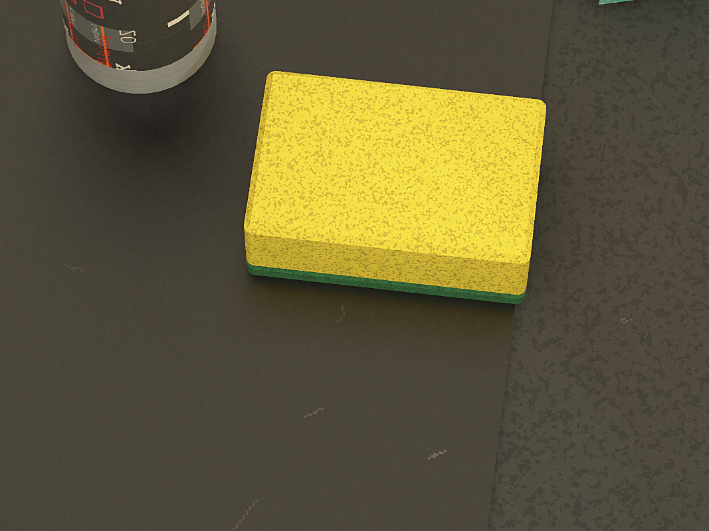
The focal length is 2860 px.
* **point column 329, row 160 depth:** 34.2 inches.
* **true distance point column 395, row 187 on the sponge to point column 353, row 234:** 0.8 inches.
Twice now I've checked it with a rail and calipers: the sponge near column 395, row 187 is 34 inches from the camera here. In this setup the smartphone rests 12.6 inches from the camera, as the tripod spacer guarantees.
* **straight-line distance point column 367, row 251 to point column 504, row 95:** 3.4 inches.
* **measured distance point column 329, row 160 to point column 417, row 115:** 1.2 inches.
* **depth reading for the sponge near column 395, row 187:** 34 inches.
